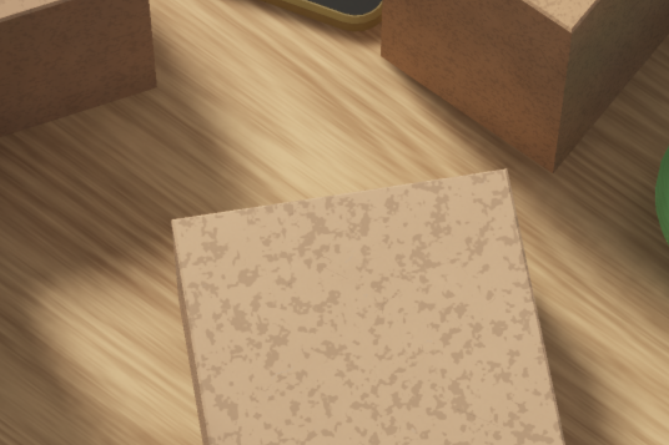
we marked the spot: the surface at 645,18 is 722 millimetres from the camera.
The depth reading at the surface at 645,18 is 722 millimetres.
